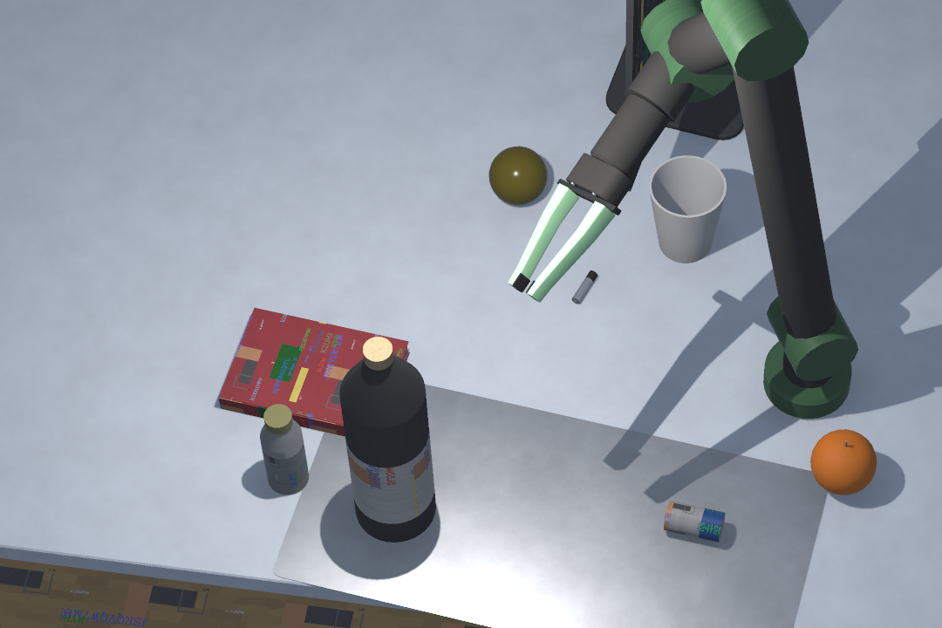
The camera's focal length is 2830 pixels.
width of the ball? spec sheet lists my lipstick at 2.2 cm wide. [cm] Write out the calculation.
Depth ≈ 328.2 cm
Edge pixels: (489, 175), (546, 175)
Apparent span = 546 − 489 = 57 px
Real span = depth × apparent span ÷ focal length = 328.2 × 57 ÷ 2830 = 6.6 cm
